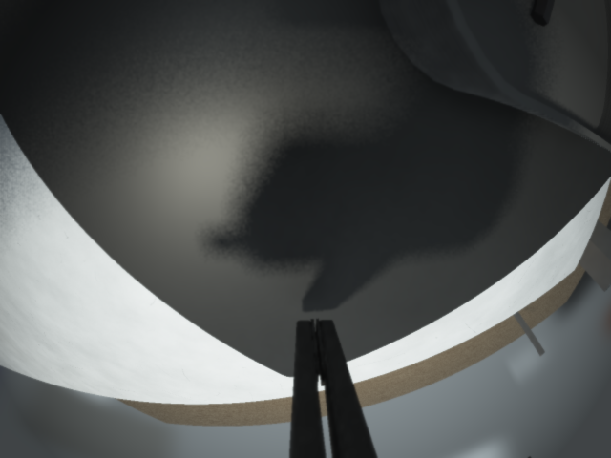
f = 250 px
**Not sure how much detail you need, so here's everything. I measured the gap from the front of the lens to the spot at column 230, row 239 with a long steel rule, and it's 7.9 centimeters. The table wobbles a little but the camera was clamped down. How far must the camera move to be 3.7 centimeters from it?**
4.2 centimeters

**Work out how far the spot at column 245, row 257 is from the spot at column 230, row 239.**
0.9 centimeters

